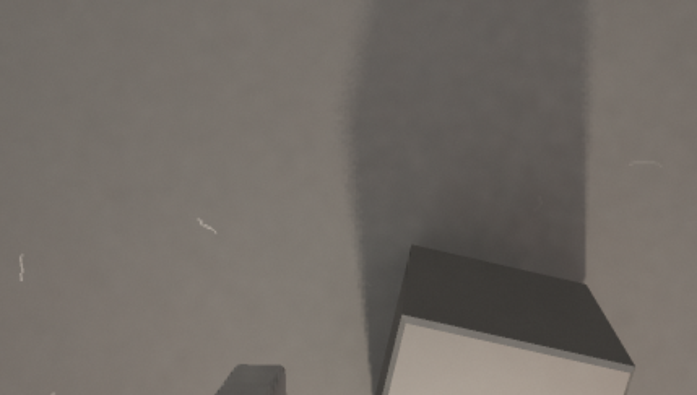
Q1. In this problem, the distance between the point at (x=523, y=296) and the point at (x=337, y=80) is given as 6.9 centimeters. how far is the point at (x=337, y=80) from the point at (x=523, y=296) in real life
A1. 6.9 centimeters.

